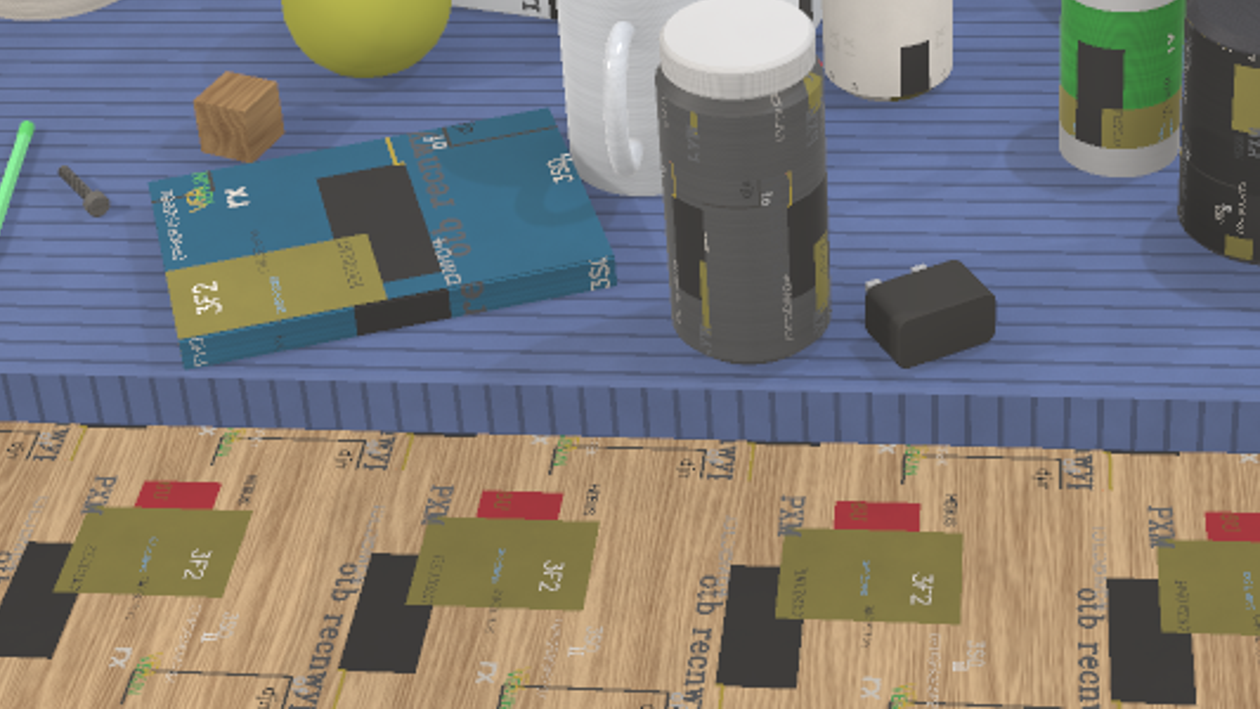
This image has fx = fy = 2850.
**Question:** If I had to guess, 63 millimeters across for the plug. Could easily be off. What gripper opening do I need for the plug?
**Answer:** Approximately 51 millimeters.

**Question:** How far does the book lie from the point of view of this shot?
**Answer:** Approximately 1258 millimeters.

